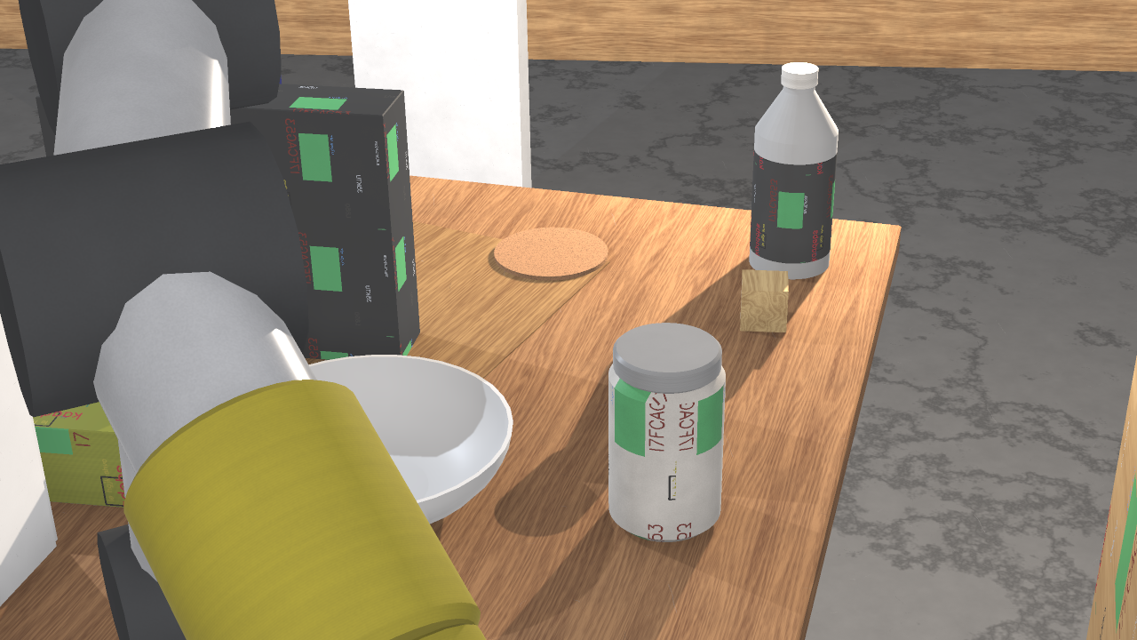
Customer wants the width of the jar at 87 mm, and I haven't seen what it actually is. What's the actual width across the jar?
Probably around 72 mm.
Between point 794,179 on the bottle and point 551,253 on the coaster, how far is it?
227 mm or so.
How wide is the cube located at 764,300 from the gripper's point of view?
I'd say 37 mm.
